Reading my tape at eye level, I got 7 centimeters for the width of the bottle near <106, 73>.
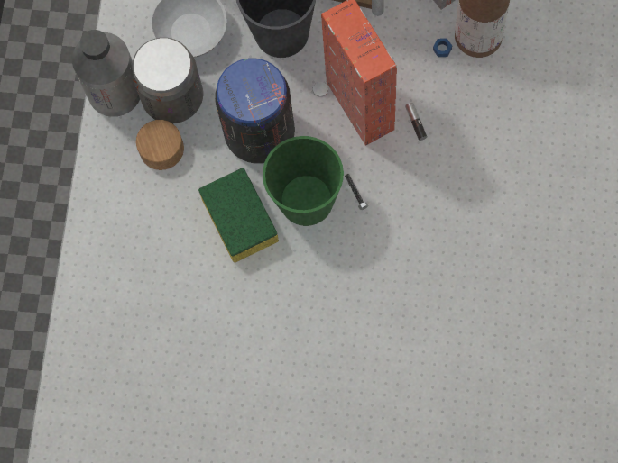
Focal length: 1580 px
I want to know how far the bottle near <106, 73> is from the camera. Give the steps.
Actual size = 7.0 cm (from the question)
Endpoints: (81, 84), (132, 60)
Size in pixels = √((132 - 81)² + (84 - 60)²) = 56 px
Depth = focal length × actual size / size in pixels = 1580 × 7.0 / 56 = 197.5 cm
